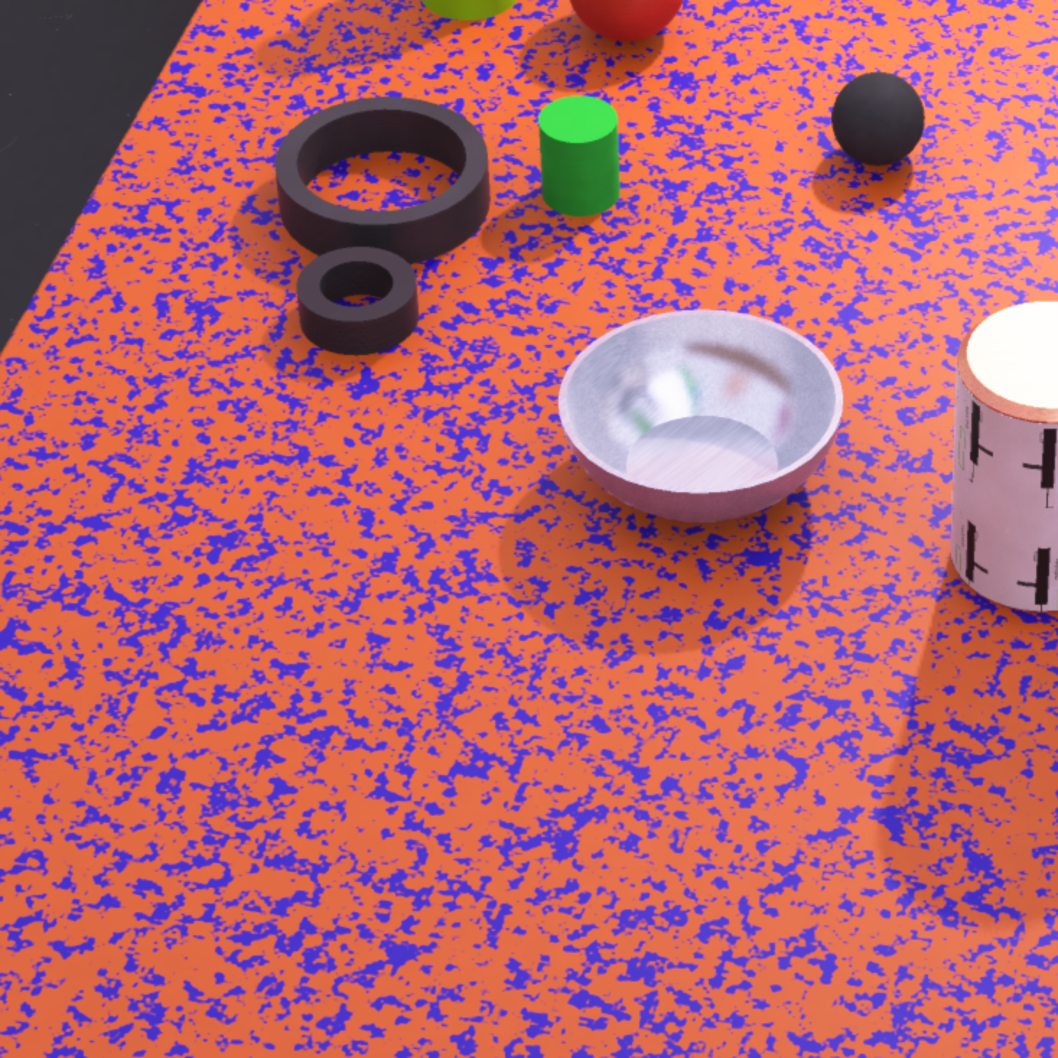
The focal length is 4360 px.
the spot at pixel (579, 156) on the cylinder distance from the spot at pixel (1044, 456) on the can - 34 cm.
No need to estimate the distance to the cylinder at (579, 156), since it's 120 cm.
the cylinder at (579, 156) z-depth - 120 cm.
